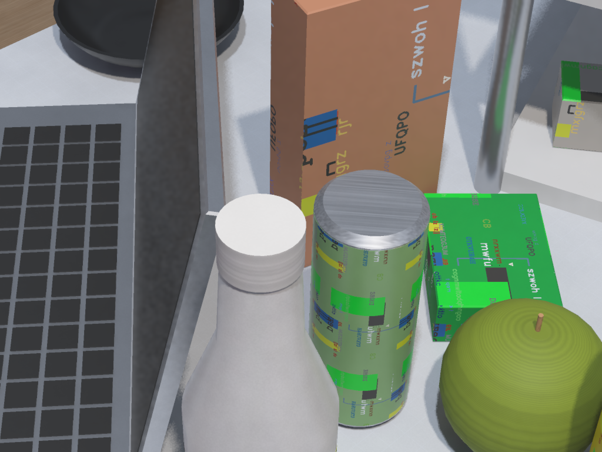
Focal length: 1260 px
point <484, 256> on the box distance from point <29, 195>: 270 millimeters
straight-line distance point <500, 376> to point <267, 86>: 337 millimeters
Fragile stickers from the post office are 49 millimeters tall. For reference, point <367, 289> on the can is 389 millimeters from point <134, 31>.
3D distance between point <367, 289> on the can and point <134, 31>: 389 millimeters
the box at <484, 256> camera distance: 694 millimeters
